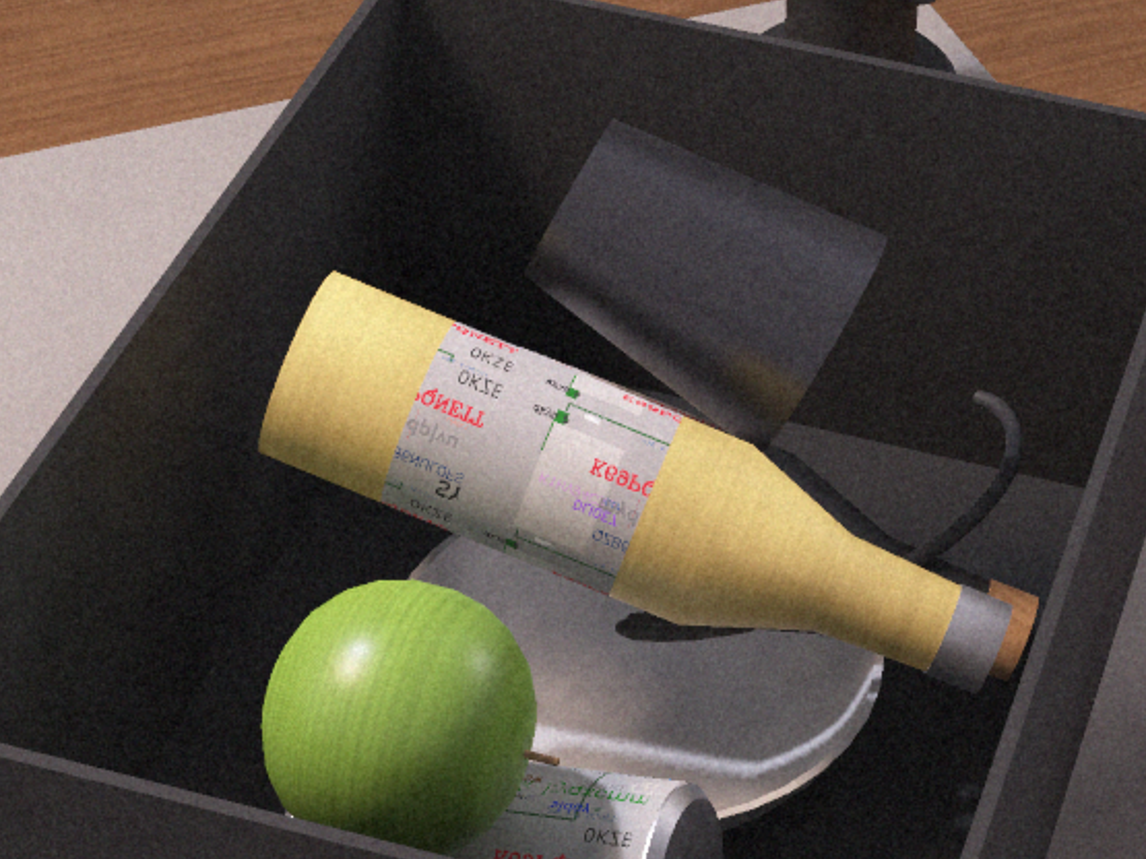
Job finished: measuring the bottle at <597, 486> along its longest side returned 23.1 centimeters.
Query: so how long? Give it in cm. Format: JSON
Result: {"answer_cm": 23.1}
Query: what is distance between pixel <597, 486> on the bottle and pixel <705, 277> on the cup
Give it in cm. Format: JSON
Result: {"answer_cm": 8.5}
